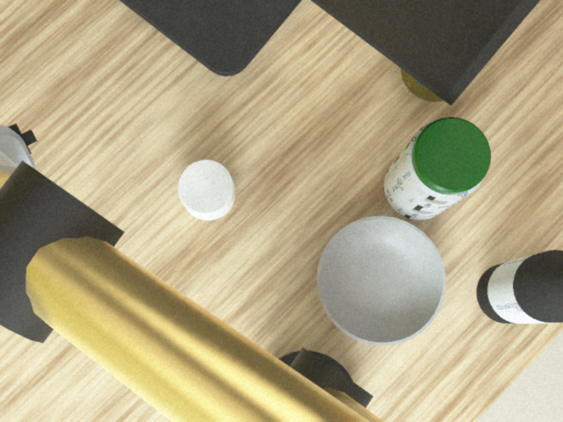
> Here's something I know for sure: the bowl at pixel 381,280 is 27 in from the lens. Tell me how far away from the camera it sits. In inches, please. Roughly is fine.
27 in, as you mentioned.
